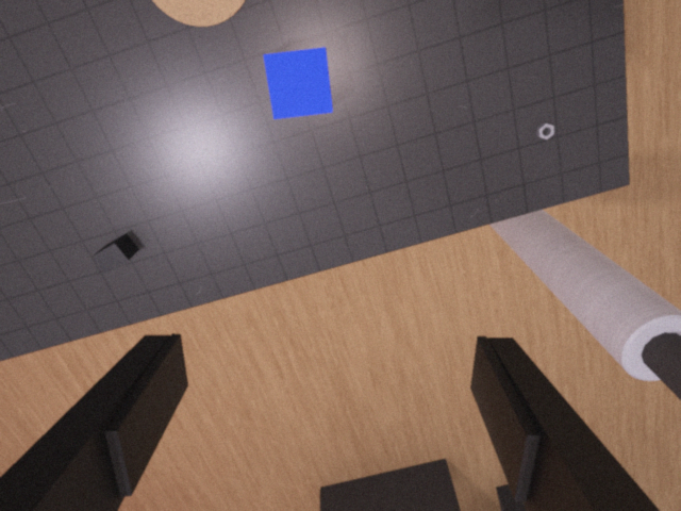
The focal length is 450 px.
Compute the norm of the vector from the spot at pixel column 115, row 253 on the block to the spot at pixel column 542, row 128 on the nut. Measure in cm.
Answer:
42.1
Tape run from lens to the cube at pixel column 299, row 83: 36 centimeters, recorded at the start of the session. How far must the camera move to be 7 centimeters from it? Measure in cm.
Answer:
29
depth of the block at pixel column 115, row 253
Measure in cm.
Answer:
44
